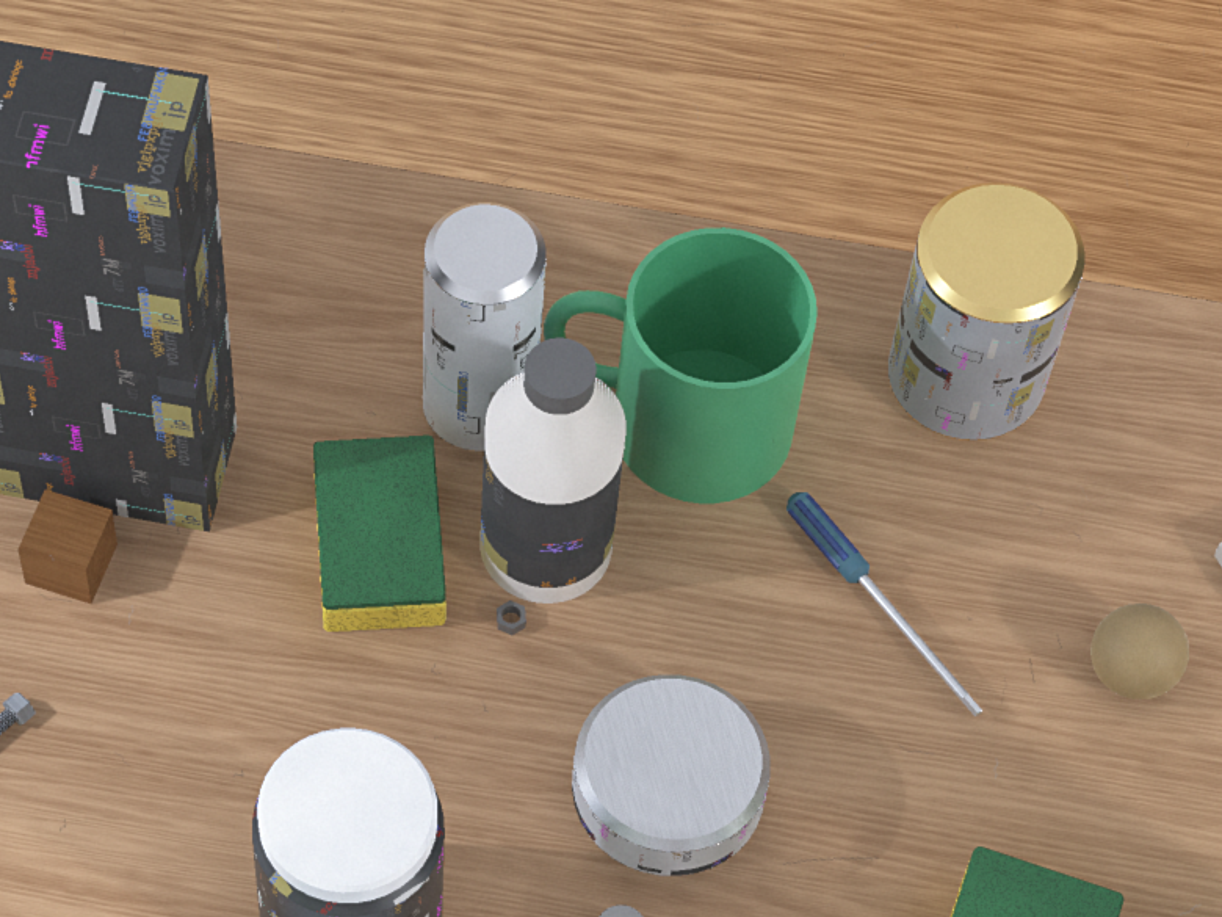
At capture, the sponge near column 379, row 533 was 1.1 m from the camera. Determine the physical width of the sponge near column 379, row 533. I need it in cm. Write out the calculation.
Depth: about 110.0 cm, as given
Endpoints: (318, 537), (440, 529)
Size in pixels = sqrt((440 - 318)^2 + (537 - 529)^2) = 122 px
Focal length: about 3370 px
True size = depth * size in pixels / focal length = 110.0 * 122 / 3370 = 4.0 cm
